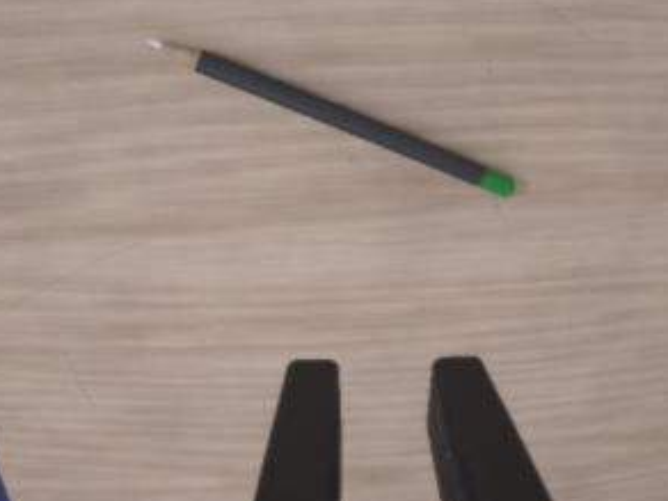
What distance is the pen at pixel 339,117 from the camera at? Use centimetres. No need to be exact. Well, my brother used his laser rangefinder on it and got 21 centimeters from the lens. 21 centimeters
